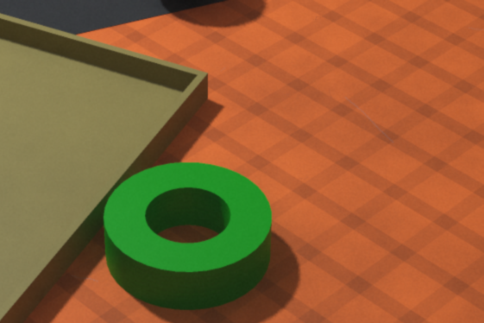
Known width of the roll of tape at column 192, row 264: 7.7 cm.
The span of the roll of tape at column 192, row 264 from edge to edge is 7.7 cm.
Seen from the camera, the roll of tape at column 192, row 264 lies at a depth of 69.1 cm.
